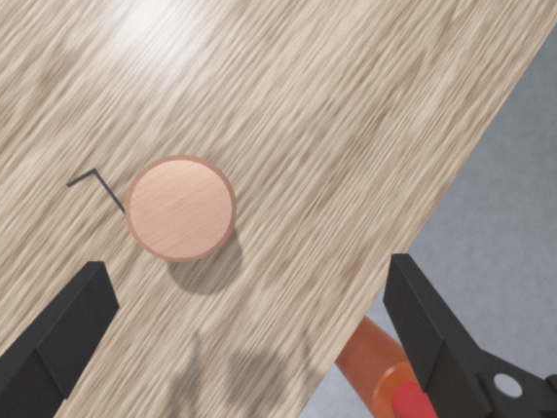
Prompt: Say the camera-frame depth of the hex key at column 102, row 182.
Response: about 28.3 cm

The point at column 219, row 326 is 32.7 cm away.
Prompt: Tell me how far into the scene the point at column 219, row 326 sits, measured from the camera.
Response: 32.7 cm

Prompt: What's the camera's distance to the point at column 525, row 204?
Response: about 146.9 cm

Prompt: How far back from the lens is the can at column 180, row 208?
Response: about 20.1 cm

